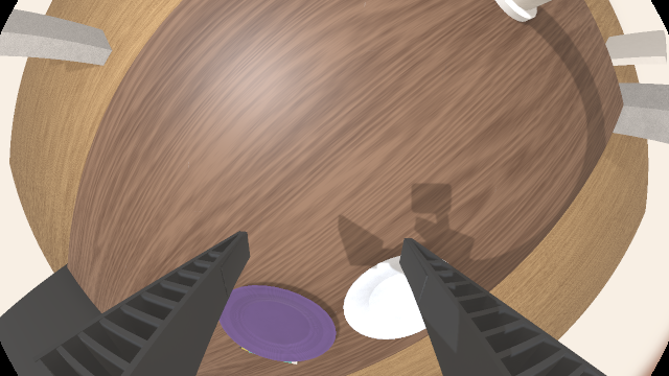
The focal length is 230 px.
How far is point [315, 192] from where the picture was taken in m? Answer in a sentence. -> The camera is 0.261 metres from point [315, 192].
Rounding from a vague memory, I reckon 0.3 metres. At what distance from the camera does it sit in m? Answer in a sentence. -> It's about 0.261 metres away.
